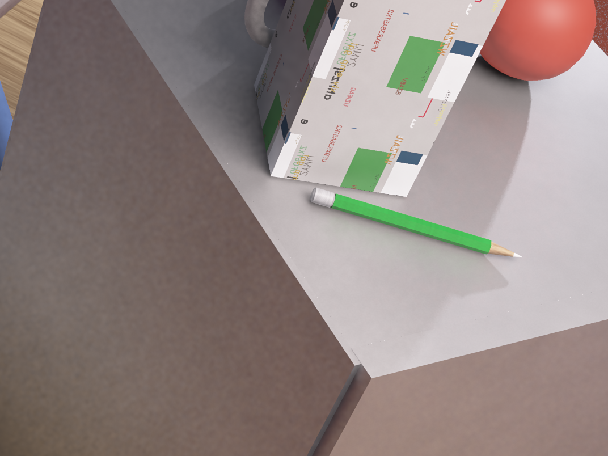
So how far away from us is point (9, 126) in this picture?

Estimated at 136.9 centimetres.

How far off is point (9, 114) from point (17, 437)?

Roughly 49.9 centimetres in a straight line.

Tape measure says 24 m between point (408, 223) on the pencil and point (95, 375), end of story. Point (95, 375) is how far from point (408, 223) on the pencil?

Roughly 24.2 centimetres. The 24 m figure must have the wrong number or unit.

